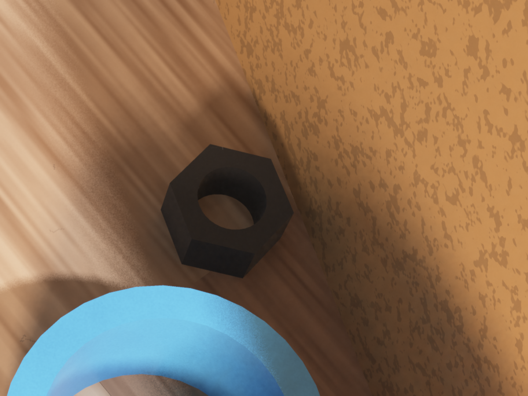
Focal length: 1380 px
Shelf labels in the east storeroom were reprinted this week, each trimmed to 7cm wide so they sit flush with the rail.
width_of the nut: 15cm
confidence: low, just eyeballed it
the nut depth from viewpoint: 49.3cm.
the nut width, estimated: 4.3cm.
